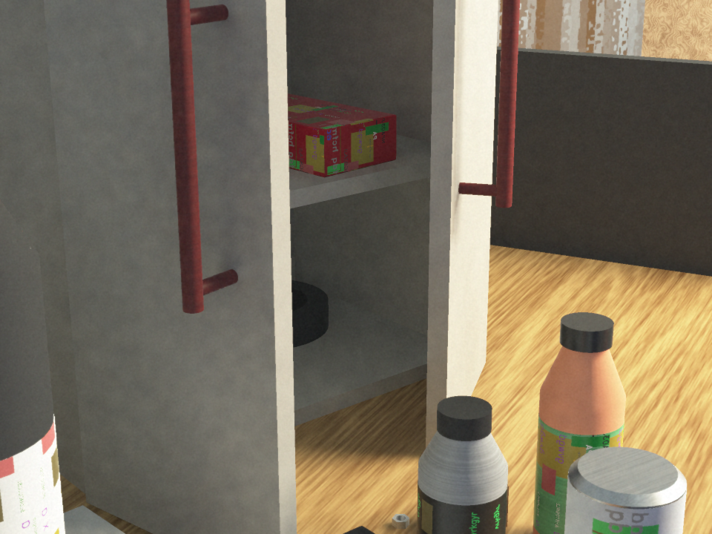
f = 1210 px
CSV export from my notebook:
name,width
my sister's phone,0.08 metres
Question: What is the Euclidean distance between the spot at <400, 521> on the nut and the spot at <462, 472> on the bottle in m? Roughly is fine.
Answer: about 0.12 metres

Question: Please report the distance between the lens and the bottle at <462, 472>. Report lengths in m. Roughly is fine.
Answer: about 0.65 metres

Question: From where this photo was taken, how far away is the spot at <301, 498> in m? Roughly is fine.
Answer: about 0.79 metres

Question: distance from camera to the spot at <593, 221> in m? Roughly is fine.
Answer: about 1.25 metres

